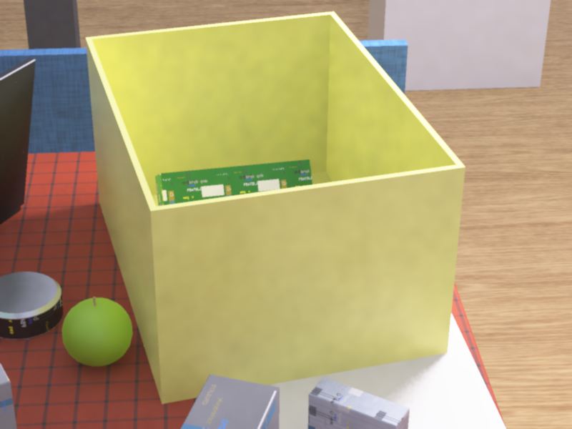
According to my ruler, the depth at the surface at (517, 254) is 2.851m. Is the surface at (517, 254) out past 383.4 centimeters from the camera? No
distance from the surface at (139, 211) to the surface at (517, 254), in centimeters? About 182.3 centimeters
